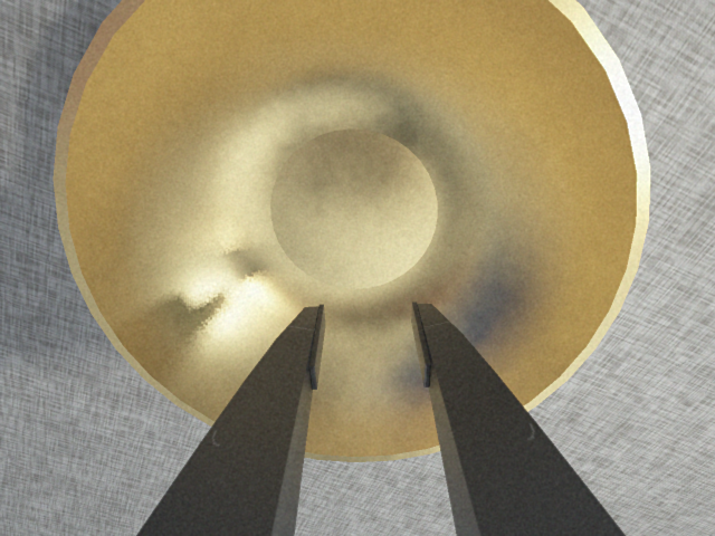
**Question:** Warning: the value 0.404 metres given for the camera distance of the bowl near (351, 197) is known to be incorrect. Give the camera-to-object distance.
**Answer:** 0.148 metres

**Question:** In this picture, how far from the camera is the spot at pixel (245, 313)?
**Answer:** 0.158 metres

